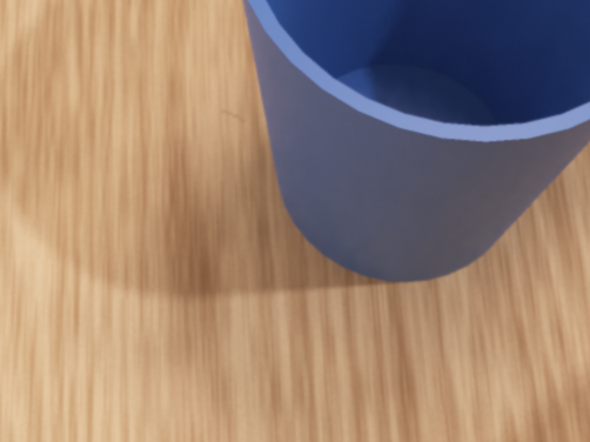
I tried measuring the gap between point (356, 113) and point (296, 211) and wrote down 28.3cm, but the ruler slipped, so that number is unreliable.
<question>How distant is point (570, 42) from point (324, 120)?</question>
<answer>8.3cm.</answer>
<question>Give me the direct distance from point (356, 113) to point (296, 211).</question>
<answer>9.1cm.</answer>
